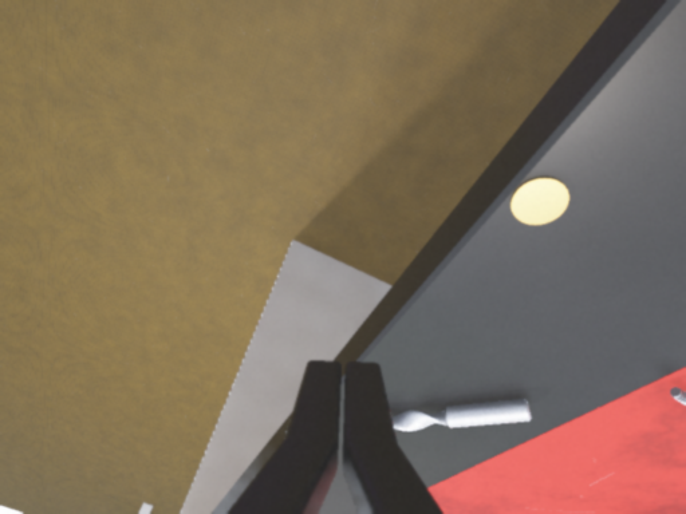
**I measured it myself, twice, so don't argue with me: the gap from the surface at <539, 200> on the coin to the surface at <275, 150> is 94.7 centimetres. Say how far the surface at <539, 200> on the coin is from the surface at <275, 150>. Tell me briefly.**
Using the given value, 94.7 centimetres.

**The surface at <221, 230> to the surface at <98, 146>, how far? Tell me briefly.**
36.7 centimetres

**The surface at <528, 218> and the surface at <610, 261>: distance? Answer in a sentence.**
I get 3.5 centimetres.

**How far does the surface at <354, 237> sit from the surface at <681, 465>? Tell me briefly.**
95.9 centimetres

